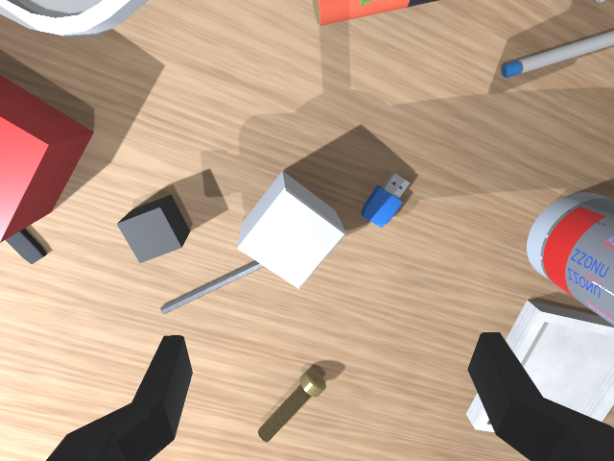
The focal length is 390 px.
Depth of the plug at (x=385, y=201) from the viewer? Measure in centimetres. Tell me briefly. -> Estimated at 24 cm.
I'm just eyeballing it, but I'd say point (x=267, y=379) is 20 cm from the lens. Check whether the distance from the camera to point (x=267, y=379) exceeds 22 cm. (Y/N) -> Y
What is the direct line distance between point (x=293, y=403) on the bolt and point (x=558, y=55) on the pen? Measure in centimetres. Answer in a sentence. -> I'd say 28 cm.
